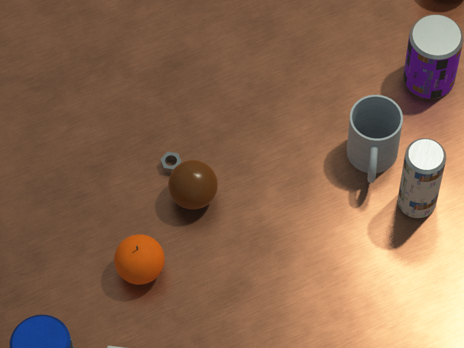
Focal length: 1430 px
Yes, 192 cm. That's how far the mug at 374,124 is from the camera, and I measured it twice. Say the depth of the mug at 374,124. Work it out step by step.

Distance from the camera = 192.0 cm, as given
So the depth is 192.0 cm.
